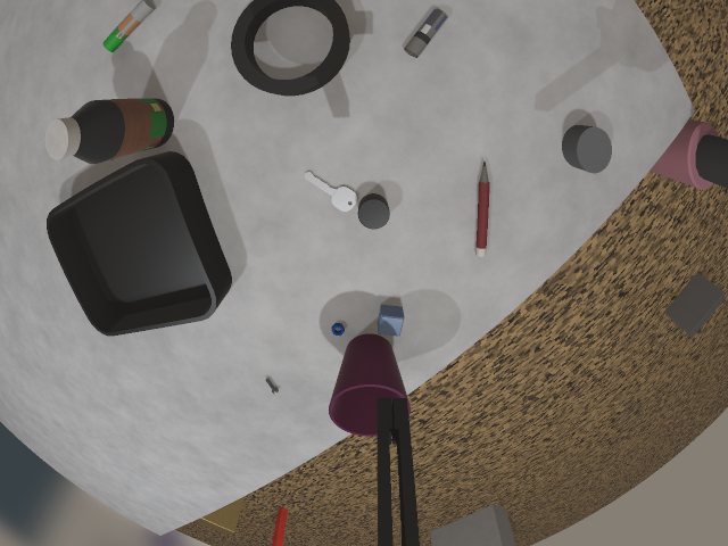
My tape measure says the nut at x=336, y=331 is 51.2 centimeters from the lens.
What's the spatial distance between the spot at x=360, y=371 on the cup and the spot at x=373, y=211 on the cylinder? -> 20.5 centimeters.
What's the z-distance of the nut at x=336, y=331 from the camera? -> 51.2 centimeters.
